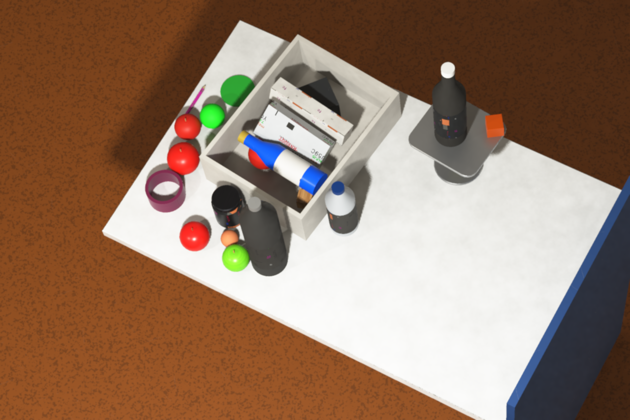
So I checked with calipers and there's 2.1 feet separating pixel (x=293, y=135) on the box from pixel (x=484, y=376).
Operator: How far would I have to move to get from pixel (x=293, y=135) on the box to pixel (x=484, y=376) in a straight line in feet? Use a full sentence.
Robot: The segment joining pixel (x=293, y=135) on the box and pixel (x=484, y=376) has a length of 2.1 feet.
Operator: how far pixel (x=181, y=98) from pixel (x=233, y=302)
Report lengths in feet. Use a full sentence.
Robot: The direct distance between pixel (x=181, y=98) and pixel (x=233, y=302) works out to 2 feet.
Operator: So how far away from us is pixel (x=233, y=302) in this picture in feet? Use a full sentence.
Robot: The depth of pixel (x=233, y=302) is 15 feet.
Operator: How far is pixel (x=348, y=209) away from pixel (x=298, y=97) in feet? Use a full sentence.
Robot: The 3D distance between pixel (x=348, y=209) and pixel (x=298, y=97) comes to 0.9 feet.
